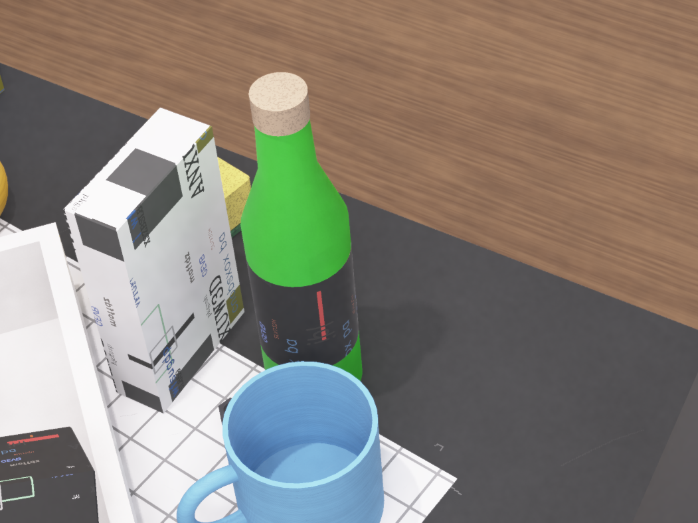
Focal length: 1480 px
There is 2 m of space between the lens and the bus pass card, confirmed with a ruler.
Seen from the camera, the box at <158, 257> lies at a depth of 0.835 m.
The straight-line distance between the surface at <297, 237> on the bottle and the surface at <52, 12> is 1.594 m.
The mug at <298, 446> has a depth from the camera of 0.879 m.
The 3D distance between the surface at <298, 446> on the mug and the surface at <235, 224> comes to 0.186 m.
